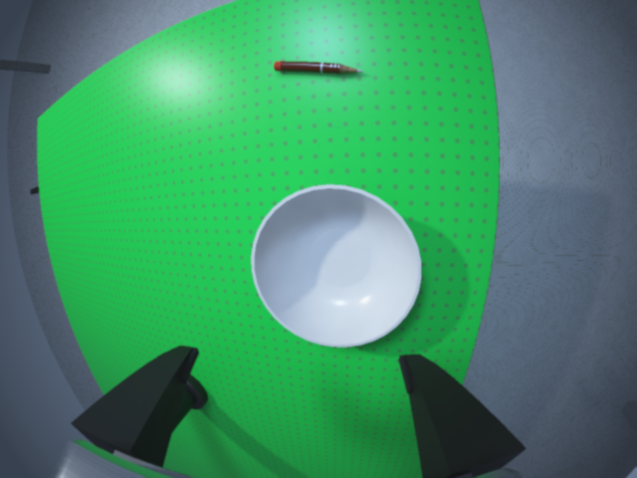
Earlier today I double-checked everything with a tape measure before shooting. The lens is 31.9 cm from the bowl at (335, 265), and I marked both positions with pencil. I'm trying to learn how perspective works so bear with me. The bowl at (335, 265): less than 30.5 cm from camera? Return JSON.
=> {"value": false}
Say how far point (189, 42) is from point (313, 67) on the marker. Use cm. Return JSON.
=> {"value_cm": 20.7}
